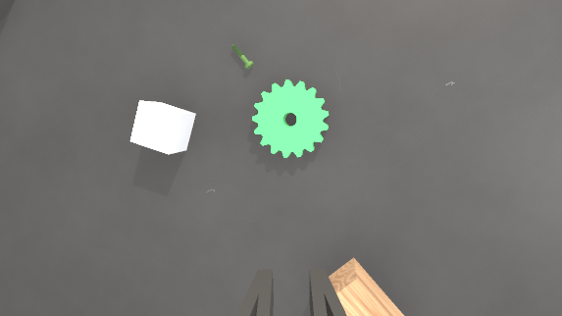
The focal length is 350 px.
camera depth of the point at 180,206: 0.238 m
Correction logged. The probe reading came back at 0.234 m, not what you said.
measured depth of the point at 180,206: 0.234 m
